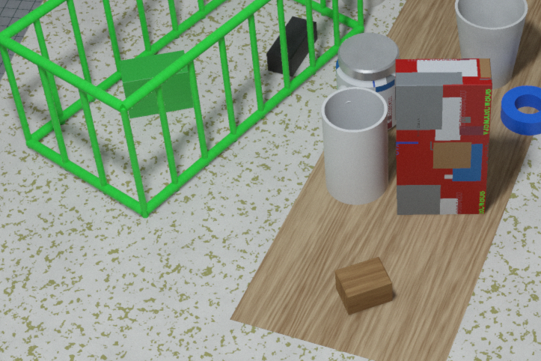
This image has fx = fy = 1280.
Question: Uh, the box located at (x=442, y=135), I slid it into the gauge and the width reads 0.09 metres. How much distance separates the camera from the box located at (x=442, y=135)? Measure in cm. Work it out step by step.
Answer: True span ≈ 9.0 cm (from the question)
Edge pixels: (396, 136), (488, 136)
Span in the image = 488 - 396 = 92 px
Distance from the camera = focal length · true span / span in the image = 1280 · 9.0 / 92 = 125.2 cm
